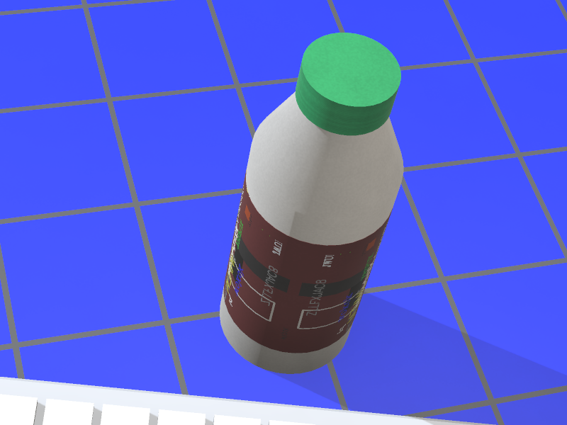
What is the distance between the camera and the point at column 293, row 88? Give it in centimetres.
About 57.2 cm

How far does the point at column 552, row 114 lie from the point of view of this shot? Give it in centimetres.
About 58.5 cm

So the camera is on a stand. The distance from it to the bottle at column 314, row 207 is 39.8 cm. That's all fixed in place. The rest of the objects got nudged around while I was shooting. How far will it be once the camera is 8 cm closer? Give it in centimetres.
31.8 cm

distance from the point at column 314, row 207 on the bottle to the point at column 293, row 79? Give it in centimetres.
About 17.2 cm

